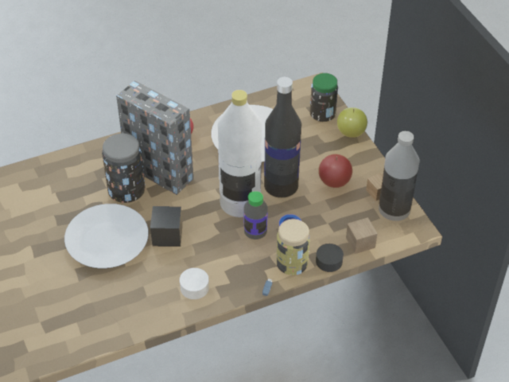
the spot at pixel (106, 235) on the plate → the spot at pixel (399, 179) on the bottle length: 0.62 m
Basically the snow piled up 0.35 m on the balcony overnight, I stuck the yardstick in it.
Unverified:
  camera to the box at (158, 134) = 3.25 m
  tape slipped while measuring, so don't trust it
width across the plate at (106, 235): 0.17 m
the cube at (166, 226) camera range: 2.08 m
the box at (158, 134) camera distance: 2.11 m
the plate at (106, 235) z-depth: 2.14 m
